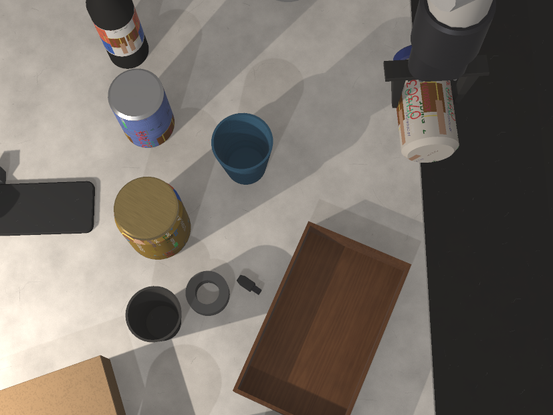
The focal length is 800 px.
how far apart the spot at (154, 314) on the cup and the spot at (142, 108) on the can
About 27.4 cm.

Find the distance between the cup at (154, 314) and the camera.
Roughly 106.7 cm from the viewpoint.

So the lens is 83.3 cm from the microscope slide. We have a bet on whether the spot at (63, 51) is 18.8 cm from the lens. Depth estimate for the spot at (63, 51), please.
118.2 cm.

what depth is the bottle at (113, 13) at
The camera is 103.1 cm from the bottle at (113, 13).

